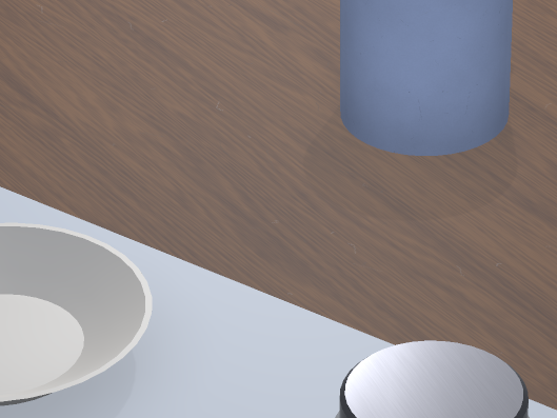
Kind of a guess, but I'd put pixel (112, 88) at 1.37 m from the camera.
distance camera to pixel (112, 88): 1.6 m
